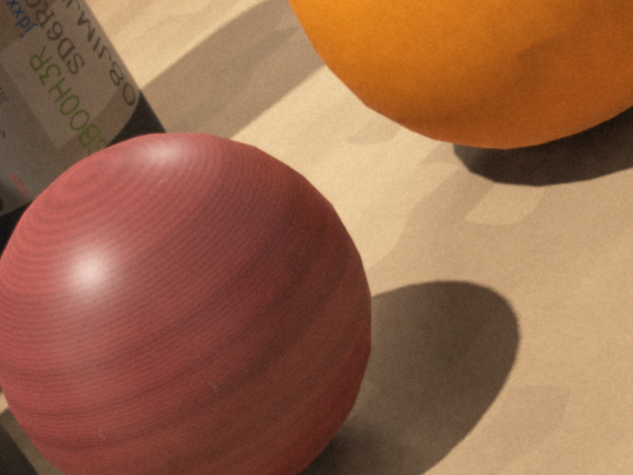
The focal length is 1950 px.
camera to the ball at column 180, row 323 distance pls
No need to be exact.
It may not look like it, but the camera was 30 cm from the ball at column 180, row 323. 30 cm.
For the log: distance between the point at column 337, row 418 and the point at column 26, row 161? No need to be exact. 15 cm.
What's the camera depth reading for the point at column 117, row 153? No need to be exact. 32 cm.
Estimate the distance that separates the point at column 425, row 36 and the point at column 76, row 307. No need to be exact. 9 cm.
